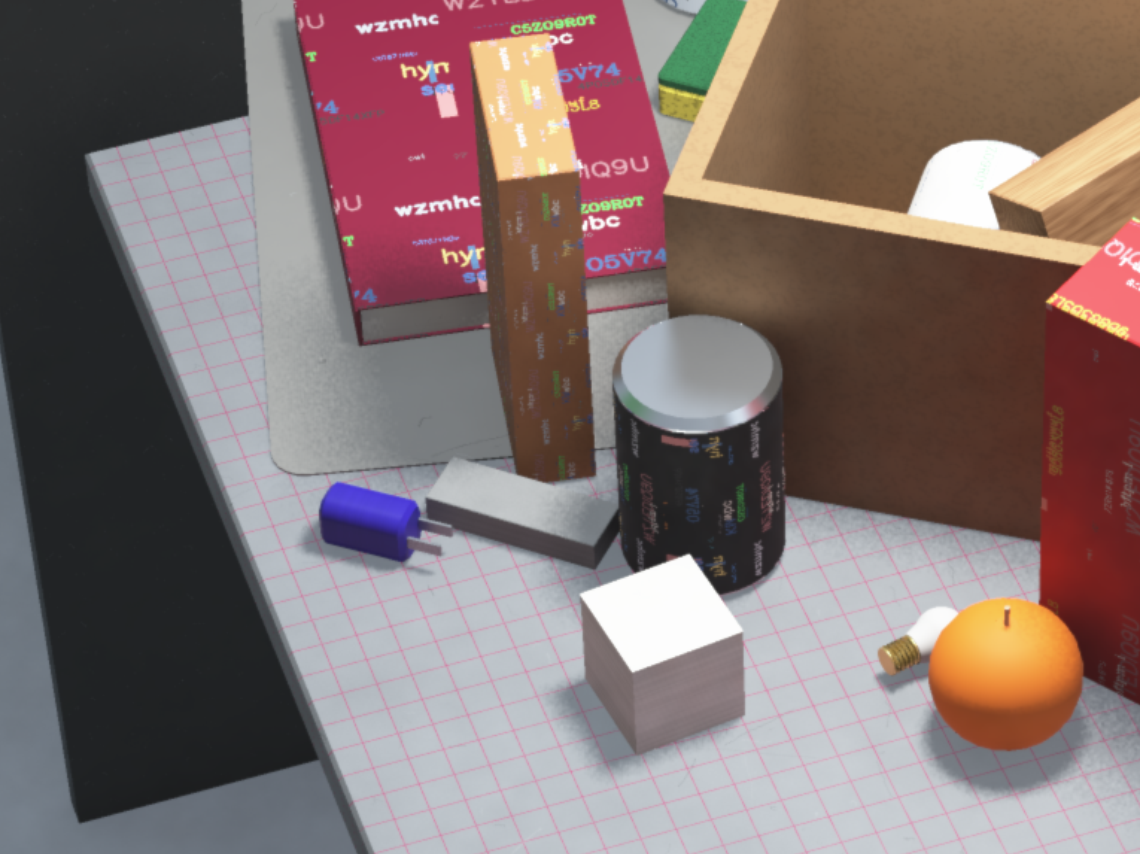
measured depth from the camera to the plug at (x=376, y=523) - 243 cm
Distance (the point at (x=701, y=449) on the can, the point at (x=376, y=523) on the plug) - 17 cm
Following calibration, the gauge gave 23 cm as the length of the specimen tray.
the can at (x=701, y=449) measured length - 11 cm
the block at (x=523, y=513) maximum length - 9 cm
